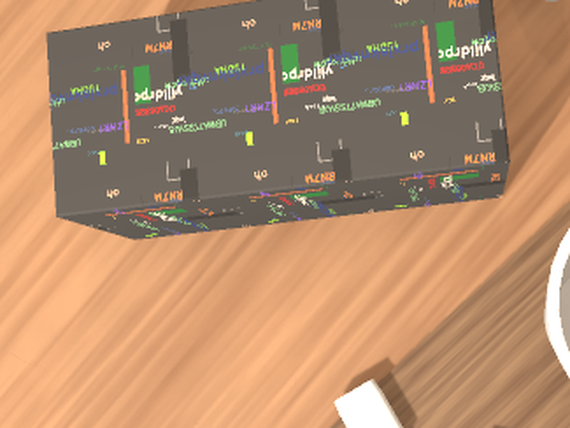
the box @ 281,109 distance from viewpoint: 24.7 cm
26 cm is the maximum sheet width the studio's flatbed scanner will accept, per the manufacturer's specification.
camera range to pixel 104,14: 34.4 cm
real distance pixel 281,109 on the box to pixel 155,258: 10.5 cm
